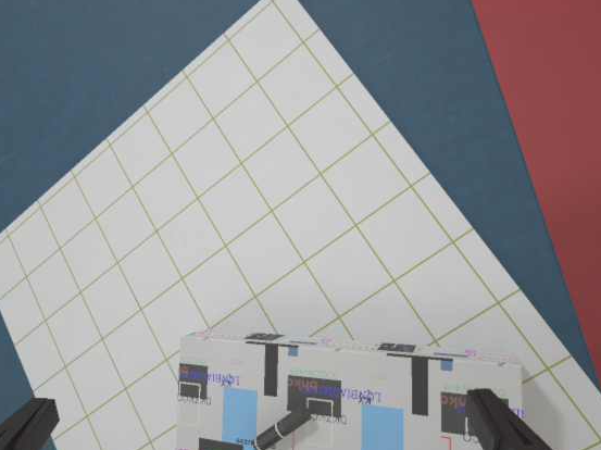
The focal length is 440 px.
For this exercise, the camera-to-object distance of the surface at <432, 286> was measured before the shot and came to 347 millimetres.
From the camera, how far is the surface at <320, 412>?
The range from the camera to the surface at <320, 412> is 323 millimetres.
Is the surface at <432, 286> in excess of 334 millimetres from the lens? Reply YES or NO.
YES.
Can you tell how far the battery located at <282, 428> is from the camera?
The z-distance from the camera to the battery located at <282, 428> is 319 millimetres.
